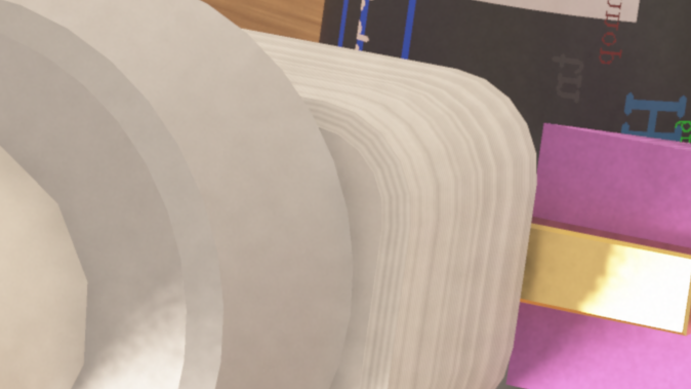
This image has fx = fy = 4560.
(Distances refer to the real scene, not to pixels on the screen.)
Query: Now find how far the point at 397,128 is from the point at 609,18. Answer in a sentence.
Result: That's roughly 0.126 m.
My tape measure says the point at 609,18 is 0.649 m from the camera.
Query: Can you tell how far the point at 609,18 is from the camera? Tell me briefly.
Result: According to the information above, 0.649 m.
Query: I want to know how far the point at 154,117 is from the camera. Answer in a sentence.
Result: The depth is 0.485 m.
